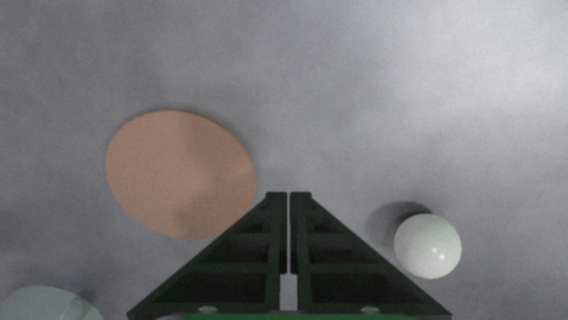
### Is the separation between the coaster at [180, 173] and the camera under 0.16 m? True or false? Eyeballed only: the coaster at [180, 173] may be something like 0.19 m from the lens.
false

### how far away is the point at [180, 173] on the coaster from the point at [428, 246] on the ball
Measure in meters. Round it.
Close to 0.16 m.

